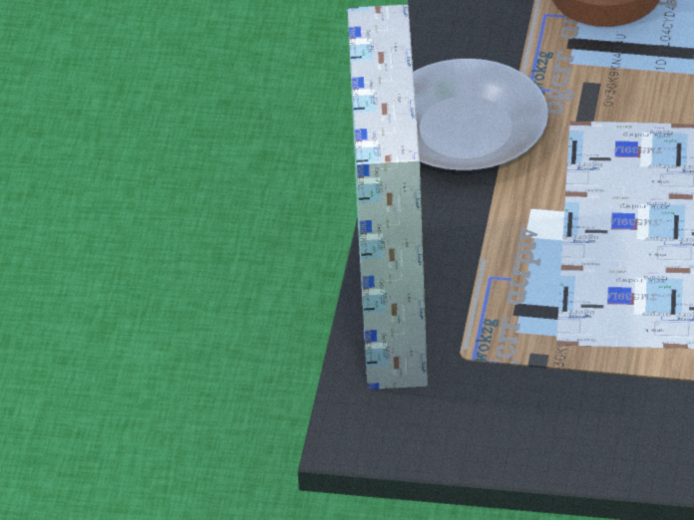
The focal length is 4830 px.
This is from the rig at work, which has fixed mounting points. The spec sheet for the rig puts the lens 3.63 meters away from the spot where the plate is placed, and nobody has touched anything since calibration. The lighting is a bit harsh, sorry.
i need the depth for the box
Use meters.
3.3 meters.
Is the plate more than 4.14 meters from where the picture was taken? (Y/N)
N.
